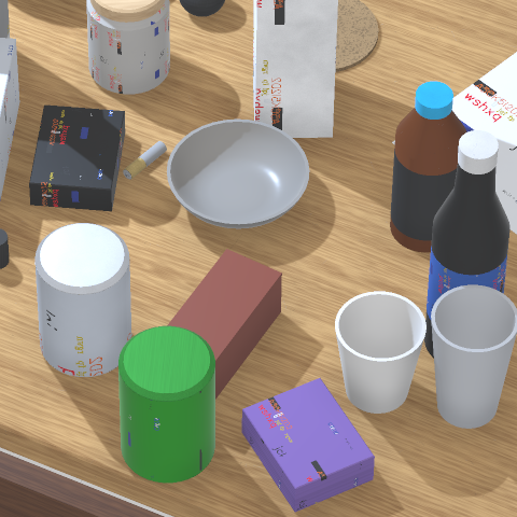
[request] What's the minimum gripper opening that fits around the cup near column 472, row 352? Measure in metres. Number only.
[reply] 0.06
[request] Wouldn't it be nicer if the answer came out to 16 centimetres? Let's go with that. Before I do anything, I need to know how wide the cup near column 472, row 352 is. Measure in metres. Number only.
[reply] 0.06
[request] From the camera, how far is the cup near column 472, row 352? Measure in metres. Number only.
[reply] 2.6
